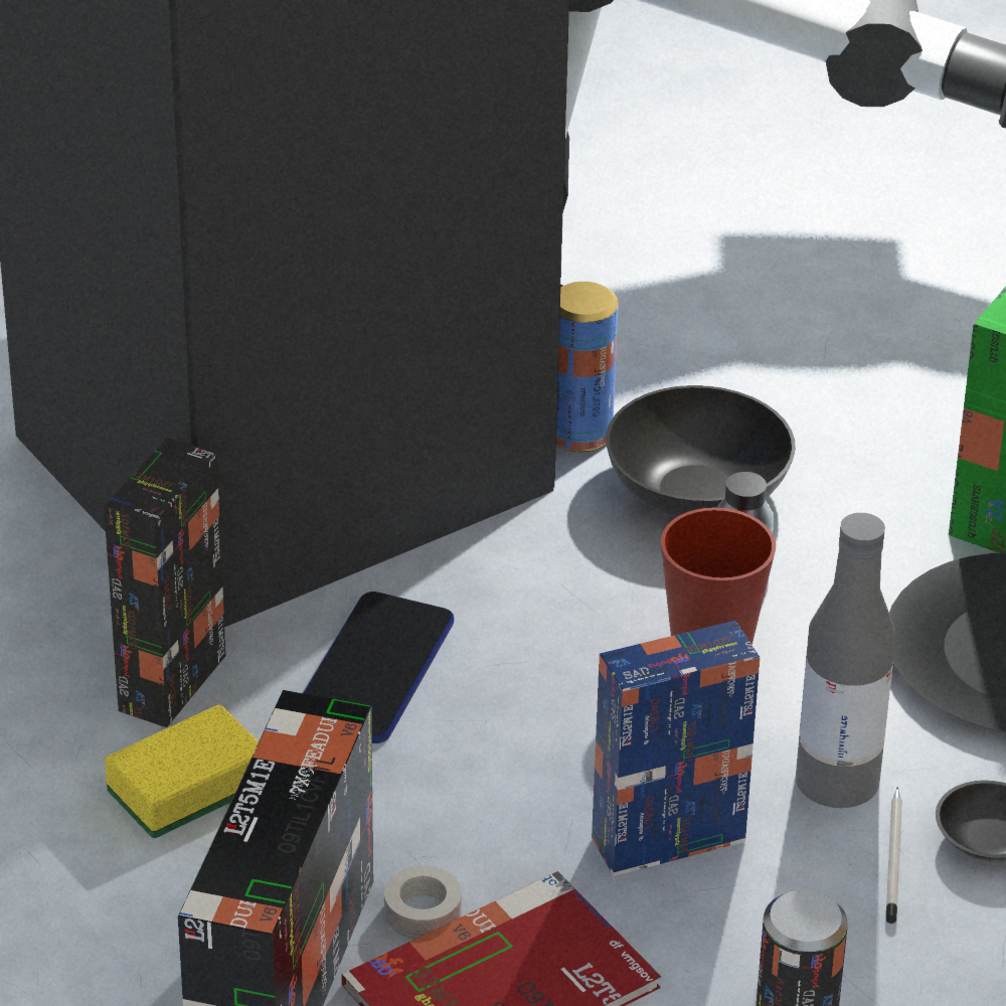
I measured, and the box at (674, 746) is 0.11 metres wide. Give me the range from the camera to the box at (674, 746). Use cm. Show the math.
Physical size ≈ 11.0 cm, as given
Edges: (596, 745), (752, 751)
Size in the image = sqrt((752 - 596)^2 + (751 - 745)^2) = 156 px
Focal length ≈ 3540 px
Distance from the camera = focal length * physical size / size in the image = 3540 * 11.0 / 156 = 249.6 cm
